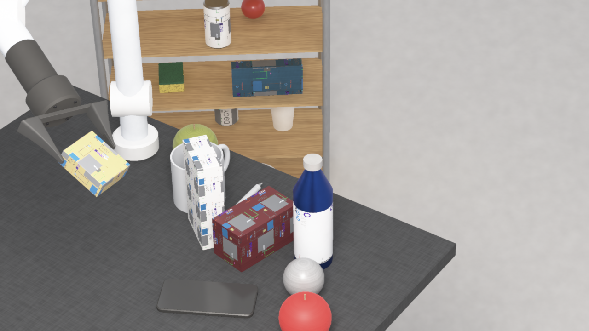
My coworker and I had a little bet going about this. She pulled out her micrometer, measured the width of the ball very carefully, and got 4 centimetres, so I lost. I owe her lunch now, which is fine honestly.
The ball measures 4 centimetres across.
